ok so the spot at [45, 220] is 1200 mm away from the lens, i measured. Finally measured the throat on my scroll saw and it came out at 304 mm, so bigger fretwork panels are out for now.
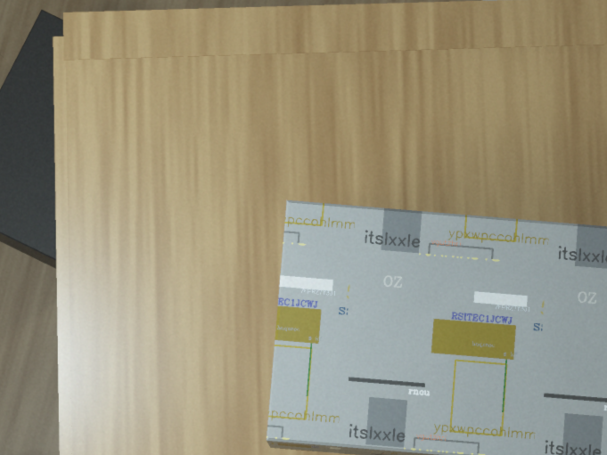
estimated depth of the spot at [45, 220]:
1200 mm.
